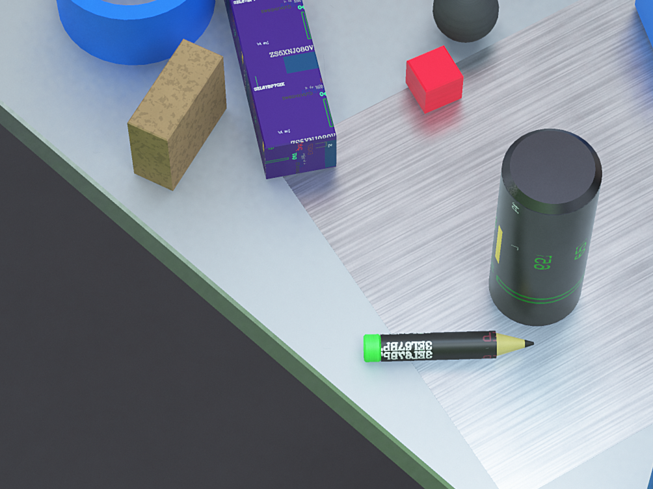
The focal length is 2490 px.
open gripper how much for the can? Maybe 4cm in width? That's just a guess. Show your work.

Distance from the camera: about 133.5 cm
Edges: (496, 220), (591, 234)
Size in pixels = sqrt((591 - 496)^2 + (234 - 220)^2) = 96 px
Real size = distance from the camera * size in pixels / focal length = 133.5 * 96 / 2490 = 5.1 cm
